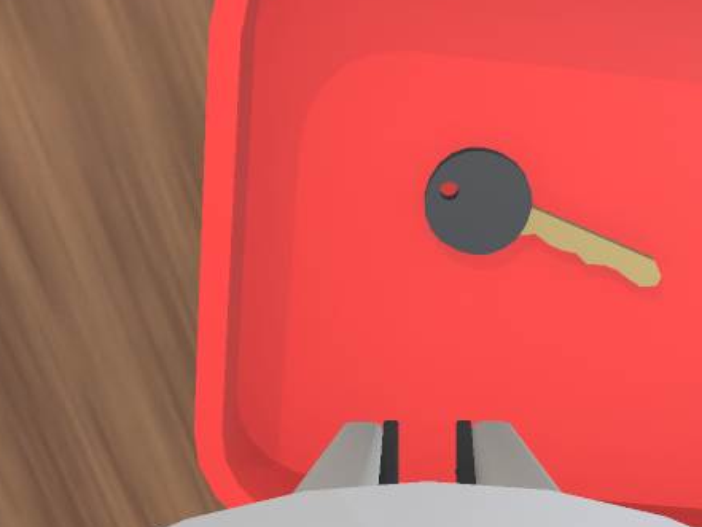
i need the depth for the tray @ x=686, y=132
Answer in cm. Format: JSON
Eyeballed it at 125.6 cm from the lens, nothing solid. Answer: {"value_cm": 21.2}
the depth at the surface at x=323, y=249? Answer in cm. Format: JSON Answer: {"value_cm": 22.6}
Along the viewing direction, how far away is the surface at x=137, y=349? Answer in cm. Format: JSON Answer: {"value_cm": 24.1}
